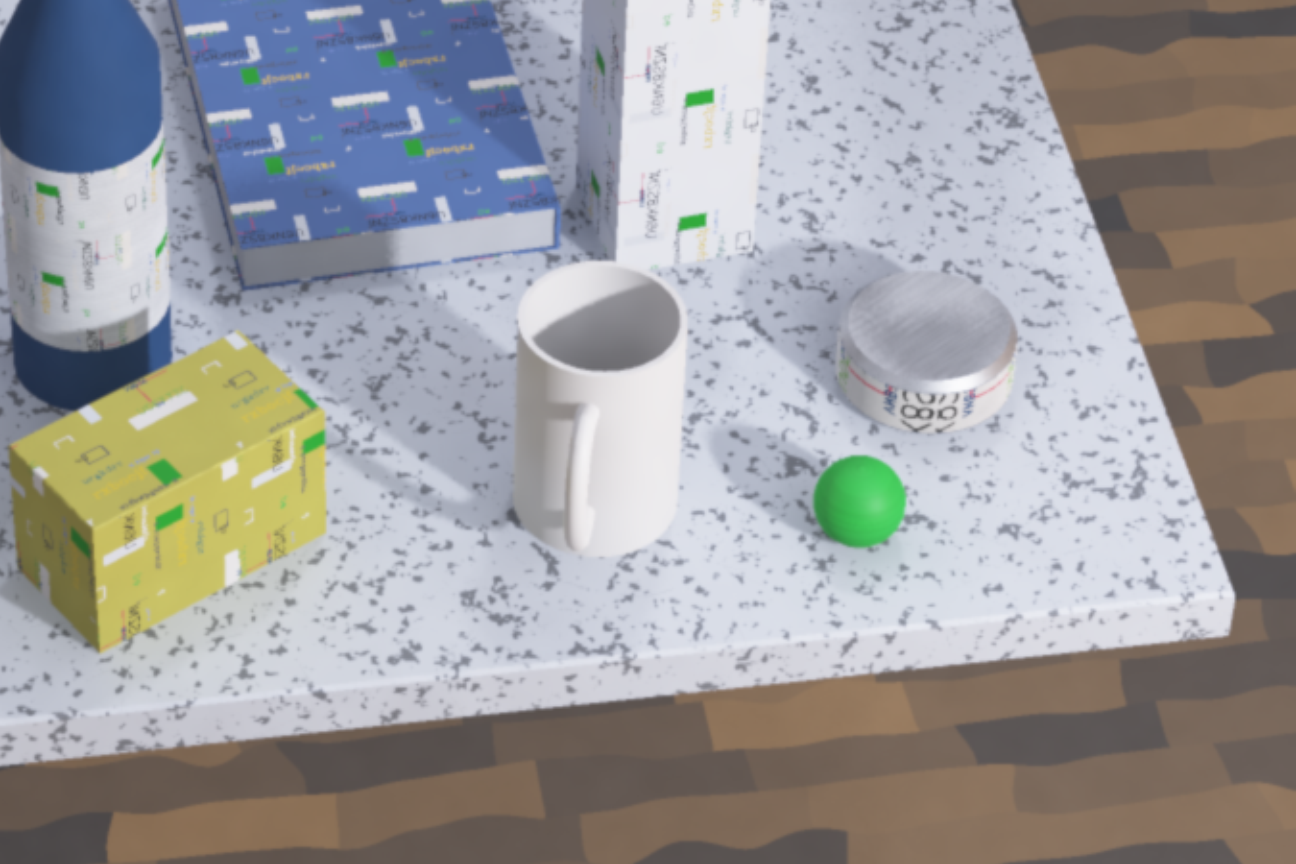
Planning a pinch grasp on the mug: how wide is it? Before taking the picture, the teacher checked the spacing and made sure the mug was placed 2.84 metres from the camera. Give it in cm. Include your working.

Distance from the camera = 284.0 cm (your figure)
Edges: (515, 406), (680, 411)
Span in pixels = √((680 − 515)² + (411 − 406)²) = 165 px
Focal length ≈ 4650 px
Physical span = distance from the camera × span in pixels / focal length = 284.0 × 165 / 4650 = 10.1 cm
